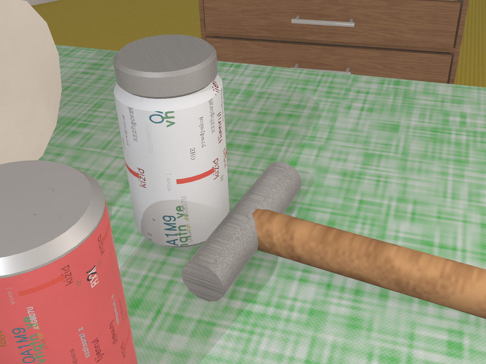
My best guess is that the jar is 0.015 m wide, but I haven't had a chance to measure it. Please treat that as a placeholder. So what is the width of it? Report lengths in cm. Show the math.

Distance from the camera ≈ 35.3 cm
Endpoints: (122, 143), (225, 138)
Apparent size = √((225 - 122)² + (143 - 138)²) = 103 px
Focal length ≈ 620 px
True size = distance from the camera × apparent size / focal length = 35.3 × 103 / 620 = 5.9 cm
